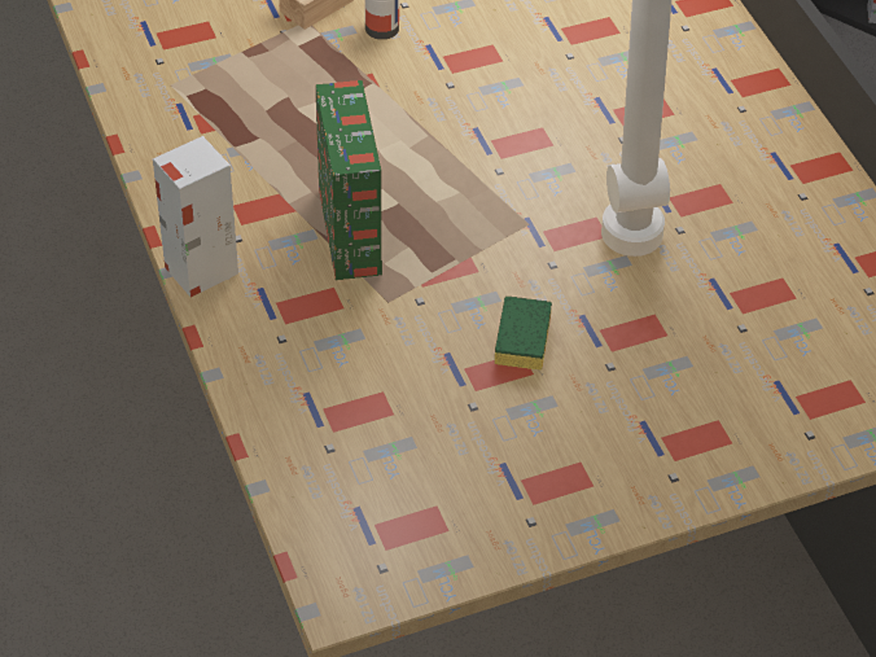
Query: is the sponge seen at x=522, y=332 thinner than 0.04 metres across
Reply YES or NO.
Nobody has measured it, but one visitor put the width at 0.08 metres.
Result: NO
